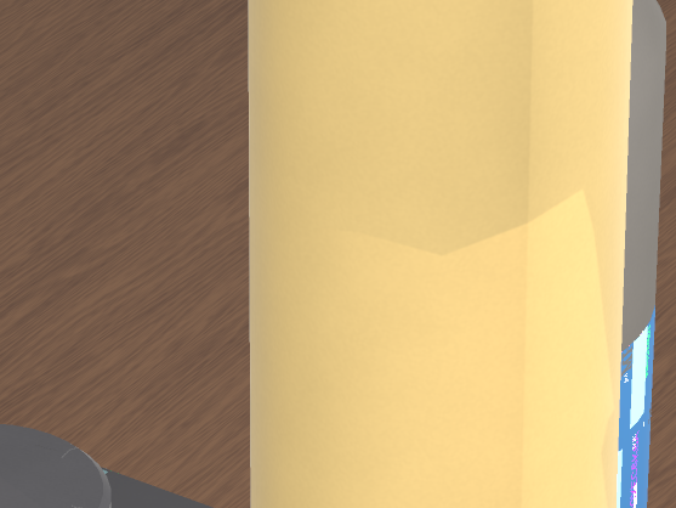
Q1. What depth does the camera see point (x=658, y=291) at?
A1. 309 cm

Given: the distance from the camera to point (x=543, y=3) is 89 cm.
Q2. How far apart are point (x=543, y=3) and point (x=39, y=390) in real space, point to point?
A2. 224 cm

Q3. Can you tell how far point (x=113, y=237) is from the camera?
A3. 325 cm

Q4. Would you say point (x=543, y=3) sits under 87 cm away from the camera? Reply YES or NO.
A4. NO

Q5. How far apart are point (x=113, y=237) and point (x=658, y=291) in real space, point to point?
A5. 30 cm

